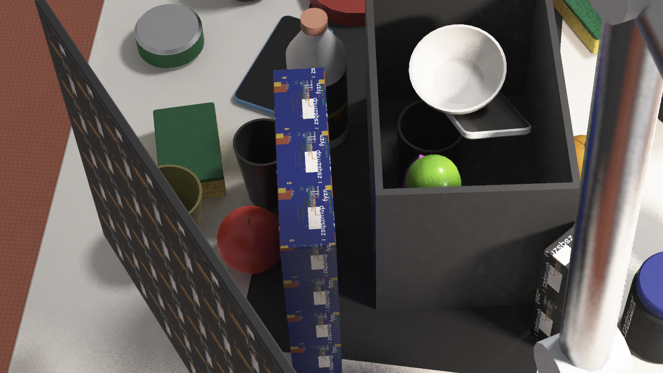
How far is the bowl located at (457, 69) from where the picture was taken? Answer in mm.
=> 1533 millimeters.
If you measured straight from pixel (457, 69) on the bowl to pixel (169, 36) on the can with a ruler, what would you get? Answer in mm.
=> 392 millimeters.
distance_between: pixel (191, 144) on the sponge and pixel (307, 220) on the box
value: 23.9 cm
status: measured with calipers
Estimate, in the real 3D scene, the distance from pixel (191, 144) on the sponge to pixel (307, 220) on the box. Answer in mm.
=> 239 millimeters.
